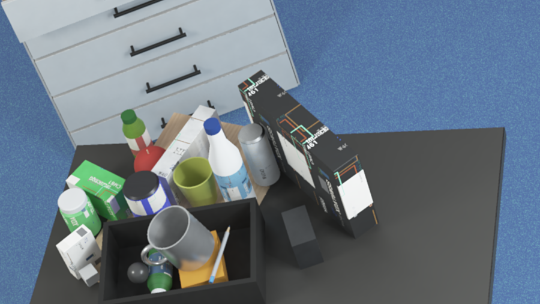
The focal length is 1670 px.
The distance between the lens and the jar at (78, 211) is 3.22 m.
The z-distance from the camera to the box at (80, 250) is 3.18 m.
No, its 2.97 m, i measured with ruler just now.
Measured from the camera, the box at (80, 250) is 2.97 m away.
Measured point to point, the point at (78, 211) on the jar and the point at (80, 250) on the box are 0.08 m apart.
